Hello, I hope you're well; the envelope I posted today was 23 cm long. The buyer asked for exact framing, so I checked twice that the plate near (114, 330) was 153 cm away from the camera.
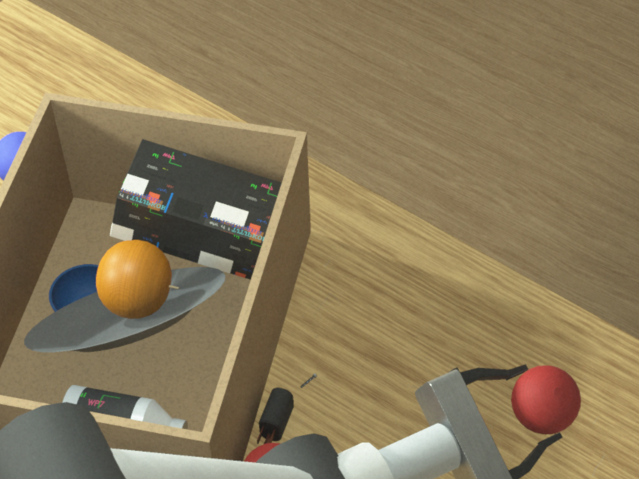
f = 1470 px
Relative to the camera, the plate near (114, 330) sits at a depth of 153 cm.
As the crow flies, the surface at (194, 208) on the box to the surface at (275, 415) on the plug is 24 cm.
